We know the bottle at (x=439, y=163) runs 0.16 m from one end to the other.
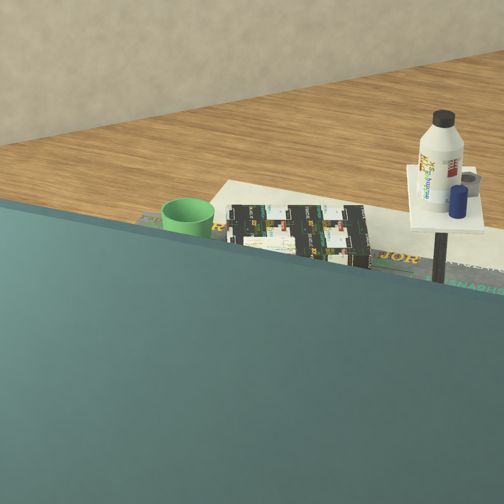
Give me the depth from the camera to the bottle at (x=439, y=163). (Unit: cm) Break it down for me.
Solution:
Real span = 16.0 cm (given)
Opposite edges: (436, 212), (444, 110)
Span in pixels = √((444 − 436)² + (212 − 110)²) = 102 px
Focal length ≈ 1870 px
Distance = focal length × real span ÷ span in pixels = 1870 × 16.0 ÷ 102 = 293.3 cm
